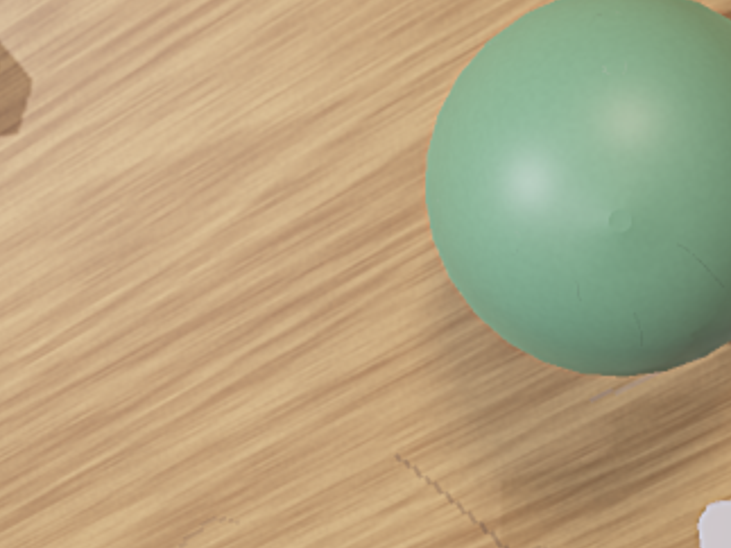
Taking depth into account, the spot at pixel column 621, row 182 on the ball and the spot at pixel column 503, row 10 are 1.9 in apart.
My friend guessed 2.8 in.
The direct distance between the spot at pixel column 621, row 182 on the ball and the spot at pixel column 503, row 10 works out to 1.9 in.
